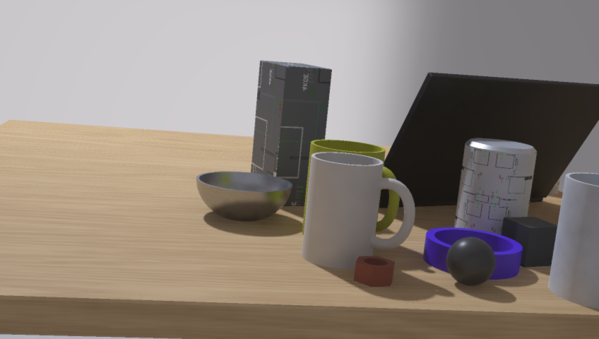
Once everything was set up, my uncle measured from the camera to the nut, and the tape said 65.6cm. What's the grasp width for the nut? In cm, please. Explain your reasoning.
Distance from the camera = 65.6 cm (from the question)
Edge pixels: (355, 269), (392, 273)
Span in the image = sqrt((392 - 355)^2 + (273 - 269)^2) = 37 px
Focal length: about 770 px
Physical span = distance from the camera * span in the image / focal length = 65.6 * 37 / 770 = 3.2 cm
